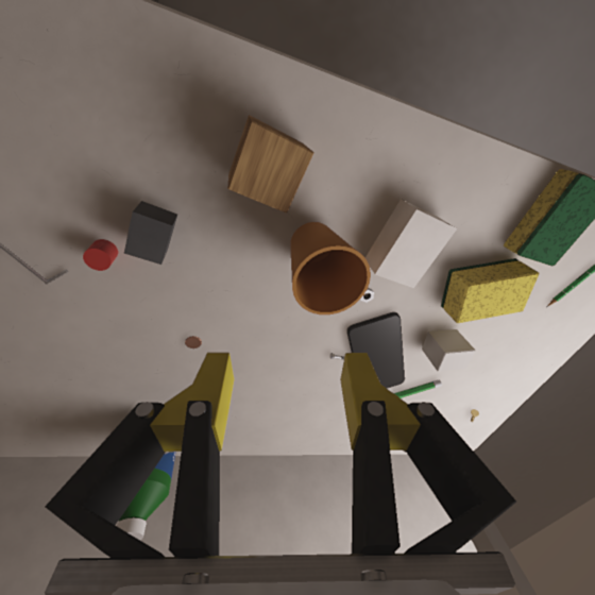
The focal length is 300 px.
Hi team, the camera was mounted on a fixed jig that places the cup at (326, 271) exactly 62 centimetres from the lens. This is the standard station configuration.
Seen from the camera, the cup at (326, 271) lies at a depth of 62 centimetres.
